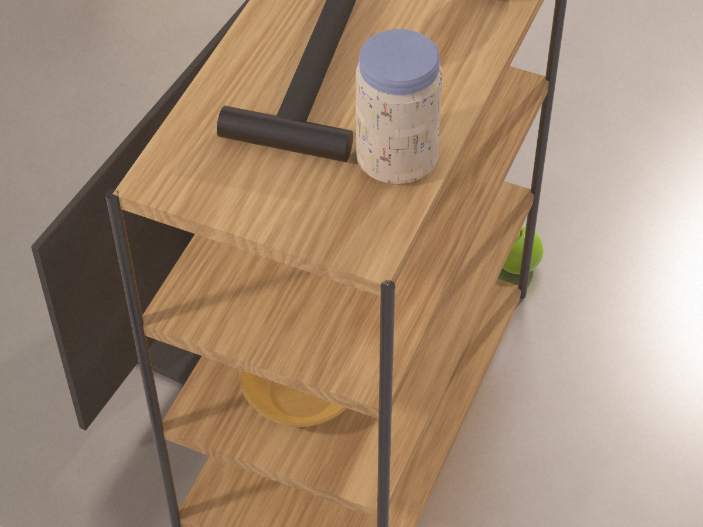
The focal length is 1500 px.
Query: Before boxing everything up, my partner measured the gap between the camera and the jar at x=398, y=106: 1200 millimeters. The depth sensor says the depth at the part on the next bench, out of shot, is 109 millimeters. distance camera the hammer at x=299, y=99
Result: About 1308 millimeters.
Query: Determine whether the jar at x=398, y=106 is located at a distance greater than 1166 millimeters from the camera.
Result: Yes.
